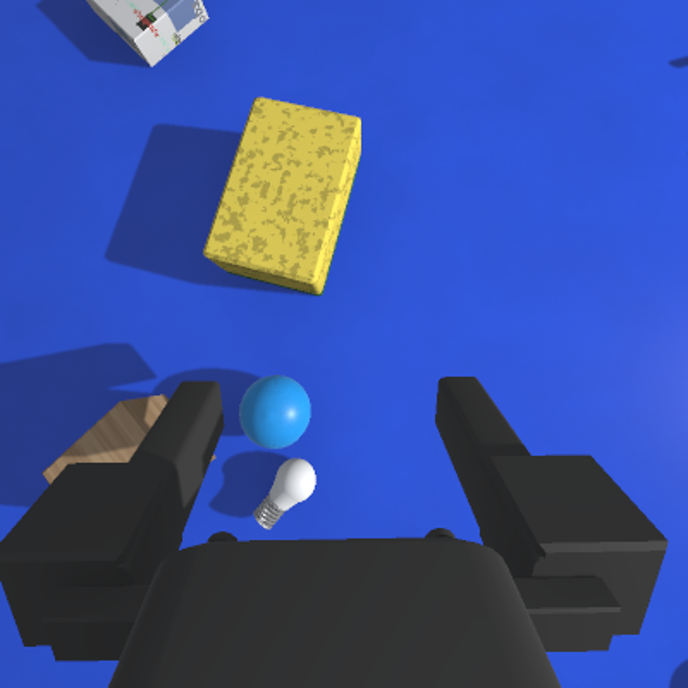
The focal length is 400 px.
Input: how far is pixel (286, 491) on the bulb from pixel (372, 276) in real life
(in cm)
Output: 11.9
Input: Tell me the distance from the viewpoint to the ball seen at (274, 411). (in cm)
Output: 18.7
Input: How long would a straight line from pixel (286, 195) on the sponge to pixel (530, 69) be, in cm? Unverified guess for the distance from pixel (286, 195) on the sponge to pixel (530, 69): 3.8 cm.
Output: 17.6
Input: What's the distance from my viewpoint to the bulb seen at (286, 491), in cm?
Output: 20.1
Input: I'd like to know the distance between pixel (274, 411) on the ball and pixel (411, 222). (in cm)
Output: 12.9
